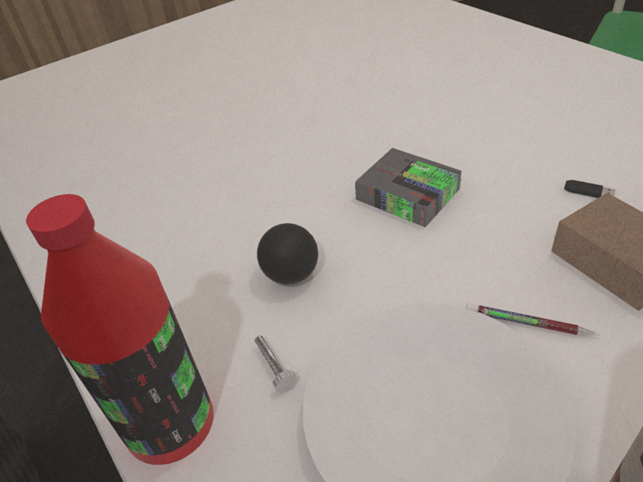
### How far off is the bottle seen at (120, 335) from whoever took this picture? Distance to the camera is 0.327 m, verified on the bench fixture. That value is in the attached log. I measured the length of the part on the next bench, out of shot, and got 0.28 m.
0.327 m

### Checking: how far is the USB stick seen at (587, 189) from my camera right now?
0.604 m

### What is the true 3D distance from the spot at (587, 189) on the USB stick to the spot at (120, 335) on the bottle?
0.504 m

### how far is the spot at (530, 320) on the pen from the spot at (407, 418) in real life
0.145 m

